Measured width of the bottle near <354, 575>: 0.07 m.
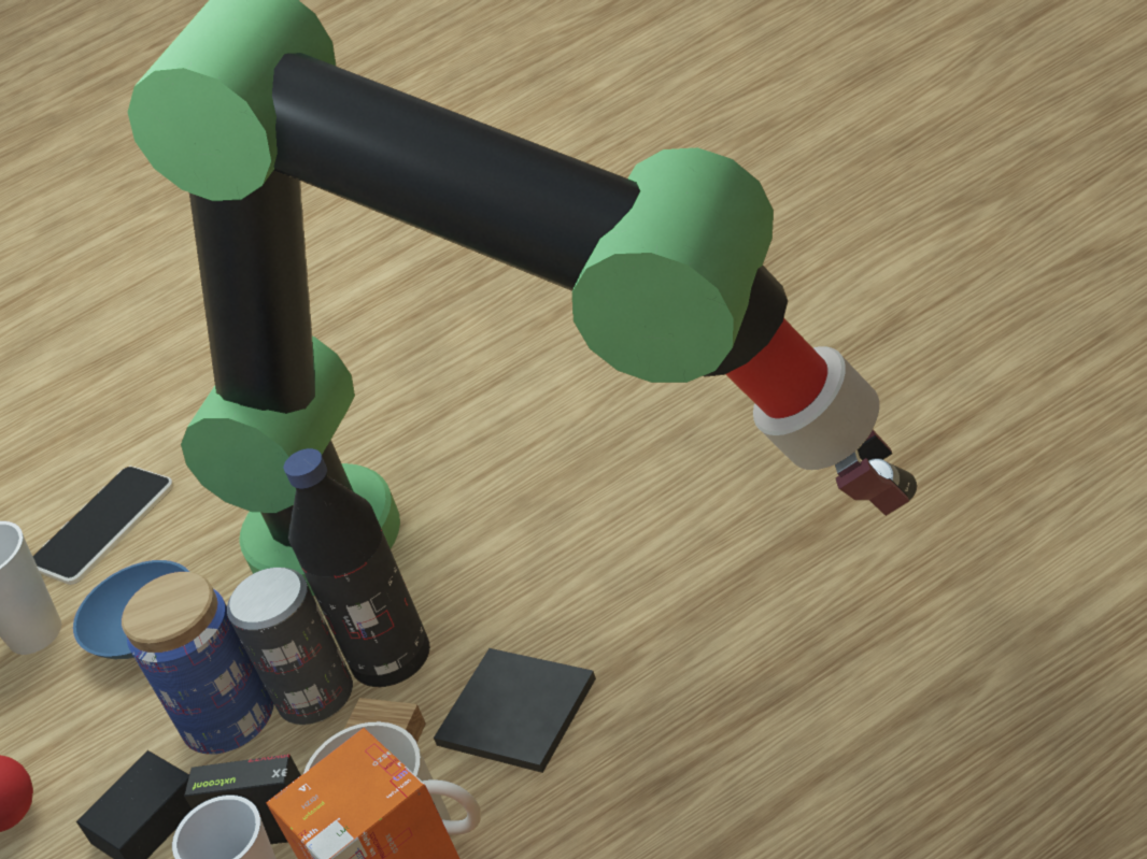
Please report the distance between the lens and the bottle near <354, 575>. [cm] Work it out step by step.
Physical size = 7.0 cm (from the question)
Opposite edges: (309, 585), (388, 548)
Size in pixels = sqrt((388 - 309)**2 + (585 - 548)**2) = 87 px
Focal length ~ 1720 px
Depth = focal length * physical size / size in pixels = 1720 * 7.0 / 87 = 138.4 cm
